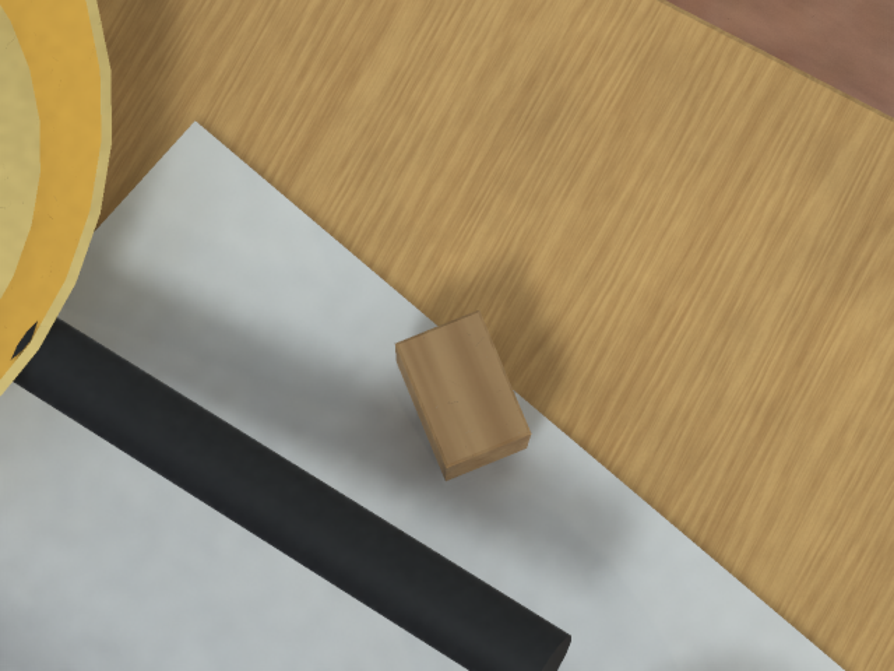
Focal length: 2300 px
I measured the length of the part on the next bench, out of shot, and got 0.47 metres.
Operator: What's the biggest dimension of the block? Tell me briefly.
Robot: Approximately 0.042 metres.
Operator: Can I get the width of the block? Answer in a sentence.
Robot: That'd be about 0.027 metres.
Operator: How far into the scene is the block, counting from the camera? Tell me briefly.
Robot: About 0.642 metres from the camera.
